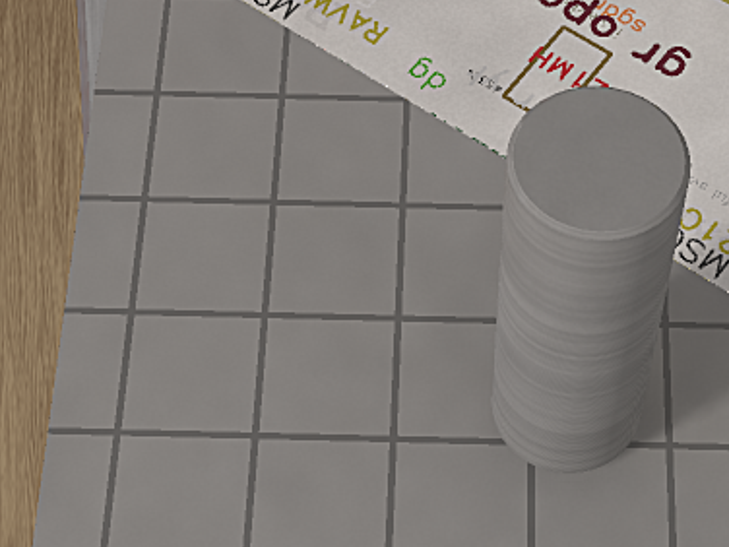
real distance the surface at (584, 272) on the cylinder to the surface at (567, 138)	2.1 cm
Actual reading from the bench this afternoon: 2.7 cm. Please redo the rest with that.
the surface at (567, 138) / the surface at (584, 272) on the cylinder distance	2.7 cm
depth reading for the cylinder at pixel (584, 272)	39.9 cm
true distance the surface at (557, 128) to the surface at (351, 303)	12.2 cm
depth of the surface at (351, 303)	50.9 cm
